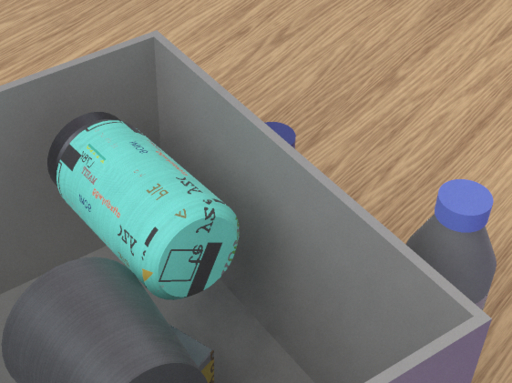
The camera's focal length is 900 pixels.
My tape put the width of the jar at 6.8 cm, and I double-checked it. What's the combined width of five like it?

34 cm.

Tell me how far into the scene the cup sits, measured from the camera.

About 47 cm.

